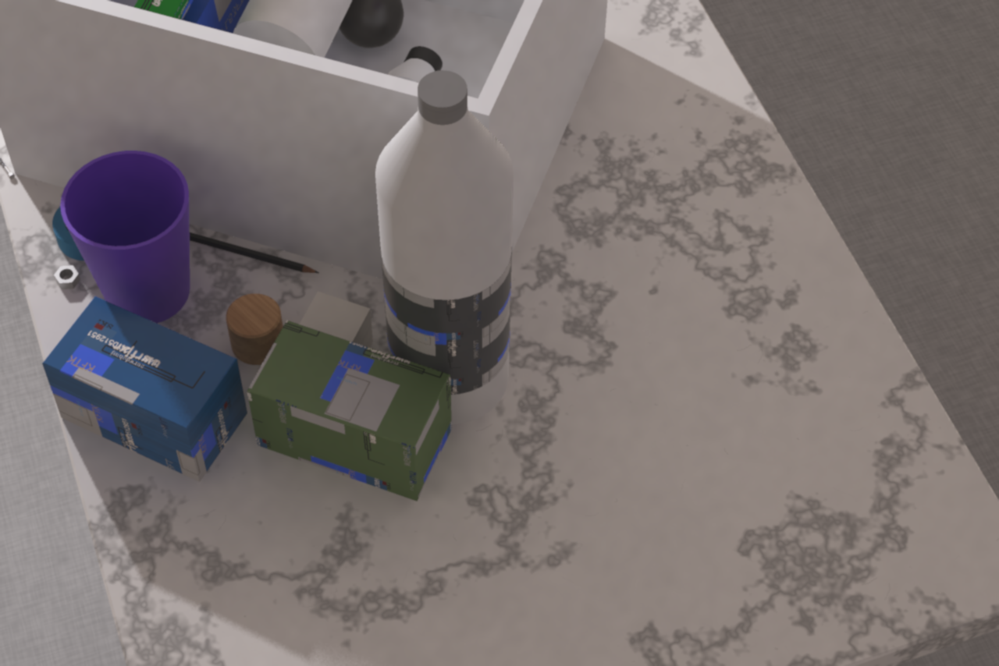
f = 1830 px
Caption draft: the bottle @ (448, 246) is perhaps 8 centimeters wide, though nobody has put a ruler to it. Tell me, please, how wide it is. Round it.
9 centimeters
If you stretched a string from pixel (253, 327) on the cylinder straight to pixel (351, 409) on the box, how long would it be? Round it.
13 centimeters
